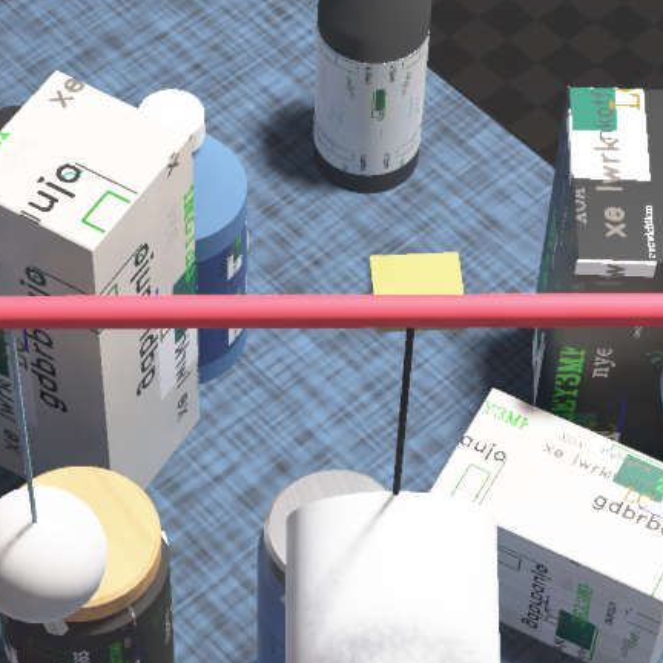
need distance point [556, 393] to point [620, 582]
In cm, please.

9.9 cm.

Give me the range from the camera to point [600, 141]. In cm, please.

105.9 cm.

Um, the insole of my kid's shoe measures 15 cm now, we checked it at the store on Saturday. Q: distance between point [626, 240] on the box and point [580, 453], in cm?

10.8 cm.

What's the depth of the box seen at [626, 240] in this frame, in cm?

102.6 cm.

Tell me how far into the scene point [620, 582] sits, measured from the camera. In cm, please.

104.2 cm.

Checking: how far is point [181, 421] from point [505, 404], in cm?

16.4 cm.

